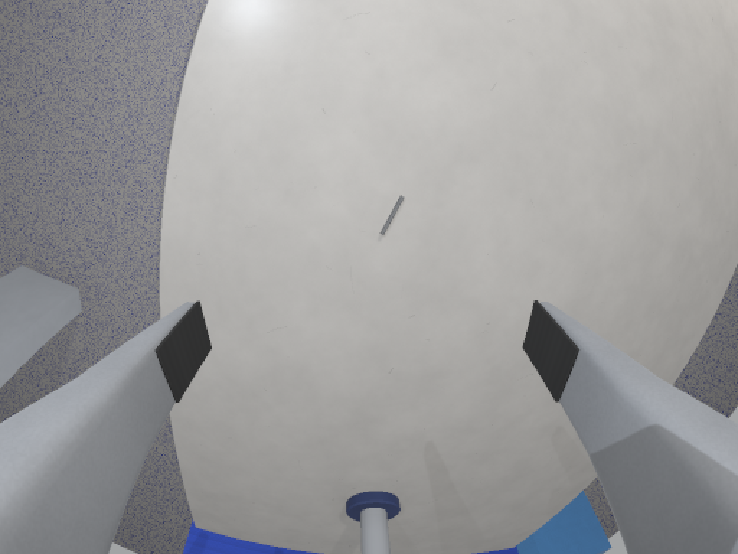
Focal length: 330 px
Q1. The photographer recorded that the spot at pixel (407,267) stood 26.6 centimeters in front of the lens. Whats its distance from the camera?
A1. 26.6 centimeters

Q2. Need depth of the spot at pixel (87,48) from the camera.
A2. Approx. 55.3 centimeters

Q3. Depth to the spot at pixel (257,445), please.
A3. Approx. 34.8 centimeters

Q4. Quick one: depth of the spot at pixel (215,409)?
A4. Approx. 32.3 centimeters

